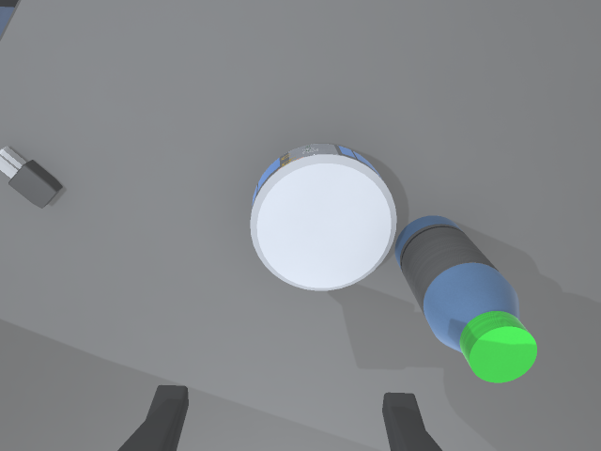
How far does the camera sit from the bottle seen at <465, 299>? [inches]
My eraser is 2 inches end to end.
9.9 inches.
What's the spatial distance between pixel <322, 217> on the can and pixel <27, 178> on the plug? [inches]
6.9 inches.
